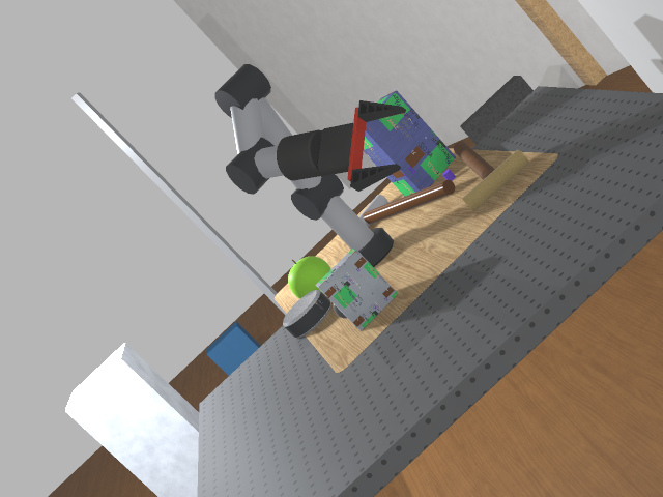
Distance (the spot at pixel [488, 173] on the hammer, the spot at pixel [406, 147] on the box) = 0.31 metres
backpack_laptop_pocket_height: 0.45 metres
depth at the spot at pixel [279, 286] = 6.06 metres
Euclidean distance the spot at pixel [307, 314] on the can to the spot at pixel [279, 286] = 4.47 metres
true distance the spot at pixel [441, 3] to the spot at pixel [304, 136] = 3.6 metres
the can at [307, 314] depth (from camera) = 1.6 metres
